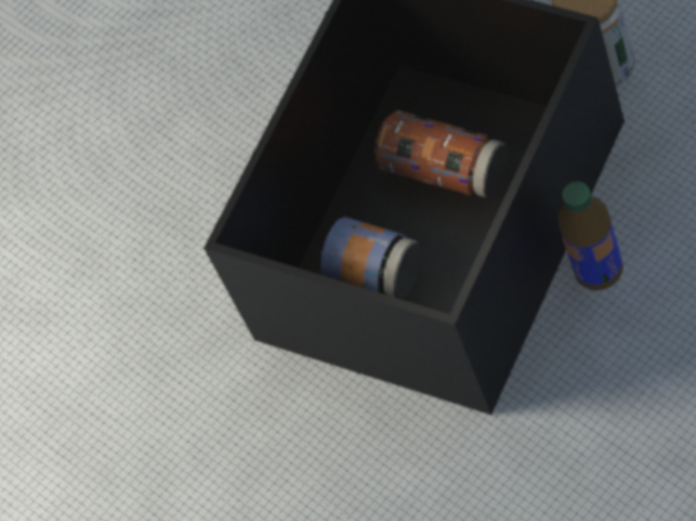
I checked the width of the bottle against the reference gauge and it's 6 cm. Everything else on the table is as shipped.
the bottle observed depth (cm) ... 321
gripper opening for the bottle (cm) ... 6
